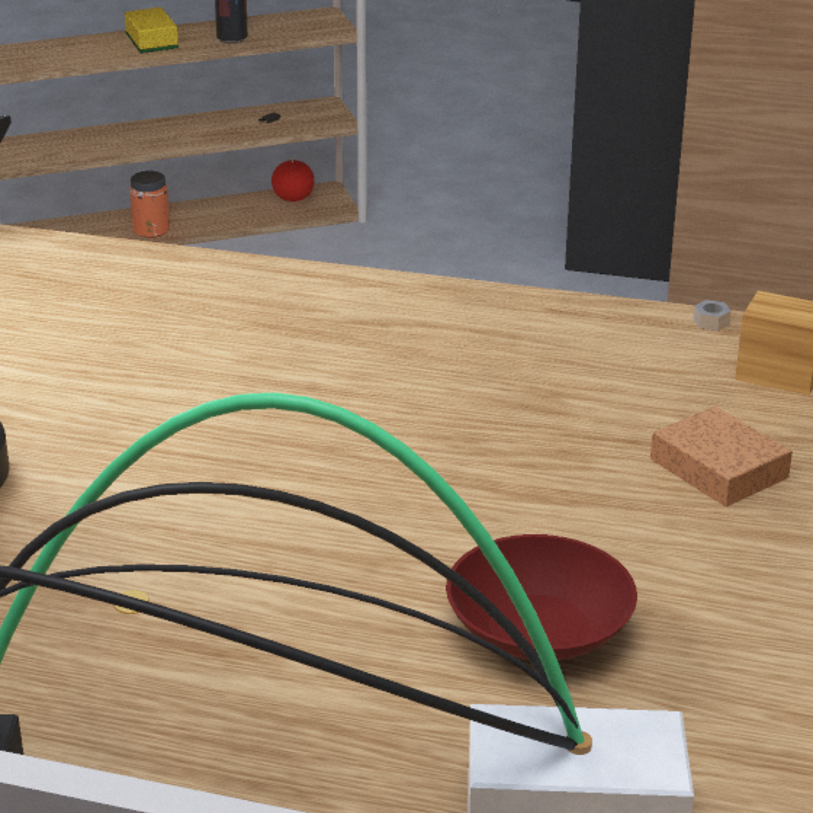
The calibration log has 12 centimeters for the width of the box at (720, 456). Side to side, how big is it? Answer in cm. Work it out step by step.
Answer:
Actual size ≈ 12.0 cm (your figure)
Answer: 12.0 cm
